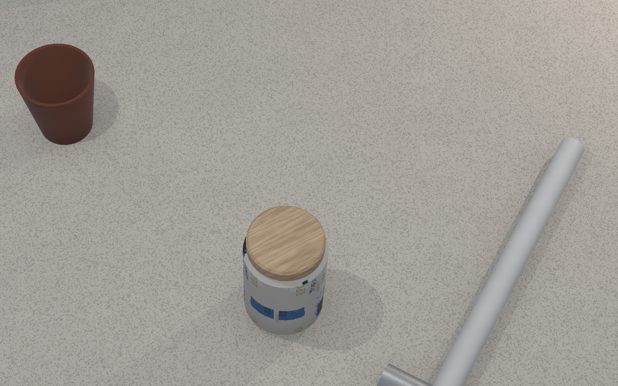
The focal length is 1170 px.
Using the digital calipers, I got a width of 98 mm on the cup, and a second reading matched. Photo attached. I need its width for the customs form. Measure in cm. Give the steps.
True span ≈ 9.8 cm (your figure)
So the width is 9.8 cm.
